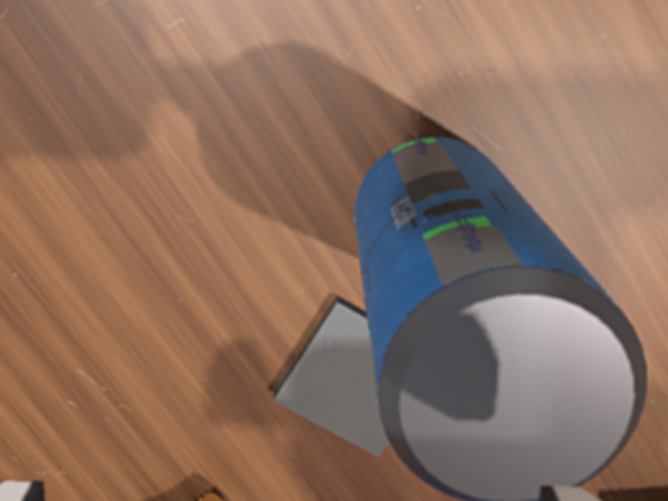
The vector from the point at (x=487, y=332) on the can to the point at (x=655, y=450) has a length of 19.7 centimetres.
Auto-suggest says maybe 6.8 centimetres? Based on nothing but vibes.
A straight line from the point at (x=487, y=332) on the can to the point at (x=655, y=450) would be 19.7 centimetres long.
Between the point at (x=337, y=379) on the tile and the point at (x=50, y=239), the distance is 11.4 centimetres.
